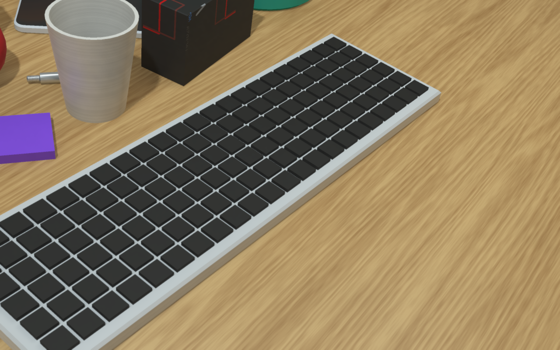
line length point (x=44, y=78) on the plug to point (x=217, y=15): 0.16 metres.
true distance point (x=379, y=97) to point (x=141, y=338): 0.32 metres.
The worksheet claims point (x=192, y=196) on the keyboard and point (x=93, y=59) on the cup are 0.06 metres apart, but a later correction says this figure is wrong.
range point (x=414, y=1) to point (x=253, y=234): 0.44 metres.
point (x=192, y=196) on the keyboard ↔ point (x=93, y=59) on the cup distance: 0.13 metres.
